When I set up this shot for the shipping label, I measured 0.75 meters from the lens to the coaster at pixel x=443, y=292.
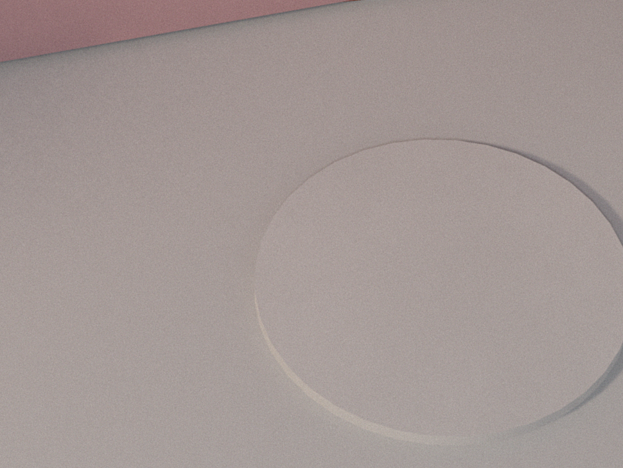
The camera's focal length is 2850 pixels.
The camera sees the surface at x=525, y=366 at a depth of 0.74 meters.
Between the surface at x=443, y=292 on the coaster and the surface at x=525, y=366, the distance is 0.03 meters.
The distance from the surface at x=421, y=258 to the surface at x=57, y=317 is 0.1 meters.
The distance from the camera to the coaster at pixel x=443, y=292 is 0.75 meters.
